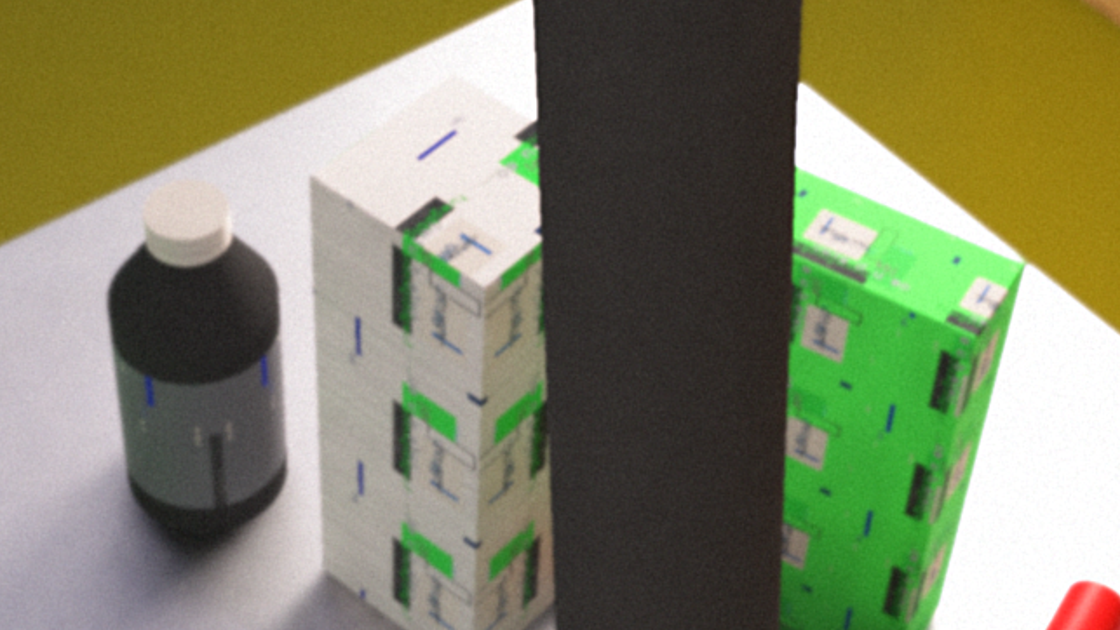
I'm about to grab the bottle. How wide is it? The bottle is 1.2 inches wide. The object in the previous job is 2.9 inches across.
1.2 inches

